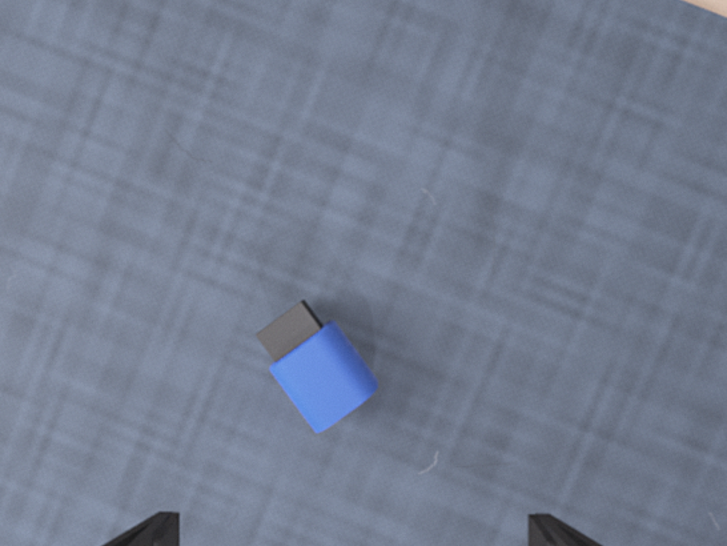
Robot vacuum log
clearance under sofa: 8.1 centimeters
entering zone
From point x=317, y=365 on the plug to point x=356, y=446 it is 3.8 centimeters.
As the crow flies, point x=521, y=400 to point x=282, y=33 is 13.7 centimeters.
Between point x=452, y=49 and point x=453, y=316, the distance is 8.3 centimeters.
